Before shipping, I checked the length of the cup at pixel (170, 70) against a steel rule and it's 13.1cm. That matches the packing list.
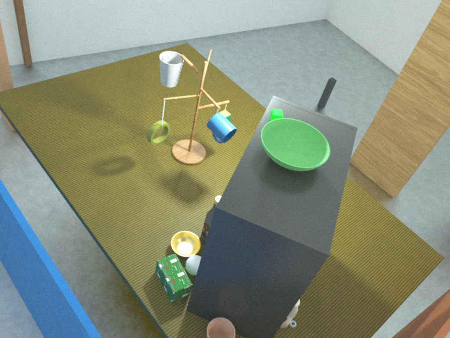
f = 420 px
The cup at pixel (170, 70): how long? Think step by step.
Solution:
Real size ~ 13.1 cm (as stated)
So the length is 13.1 cm.
